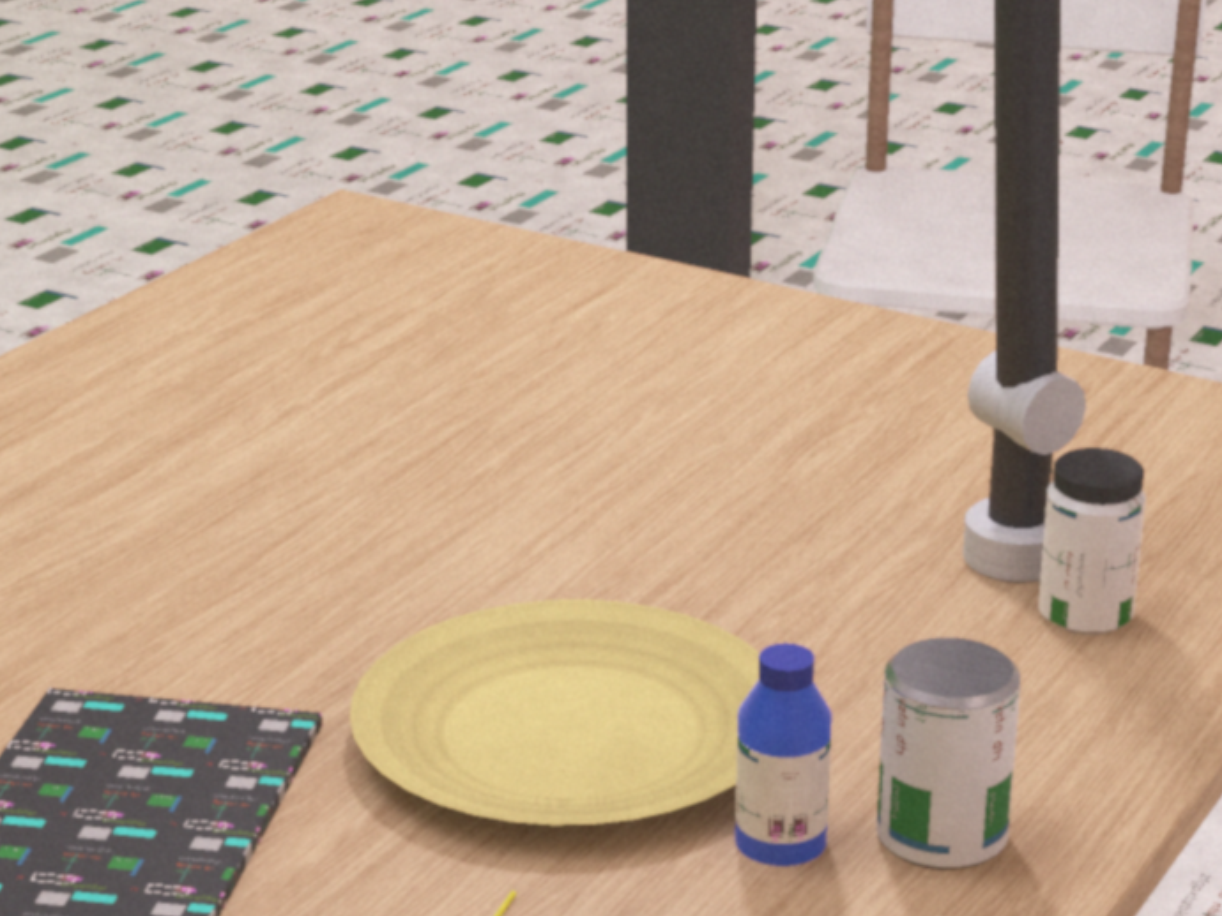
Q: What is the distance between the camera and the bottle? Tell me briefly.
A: The bottle sits about 144 centimetres away.
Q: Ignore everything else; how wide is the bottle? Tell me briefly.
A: It's about 5 centimetres across.
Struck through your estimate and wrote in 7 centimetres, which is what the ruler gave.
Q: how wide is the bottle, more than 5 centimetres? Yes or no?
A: yes
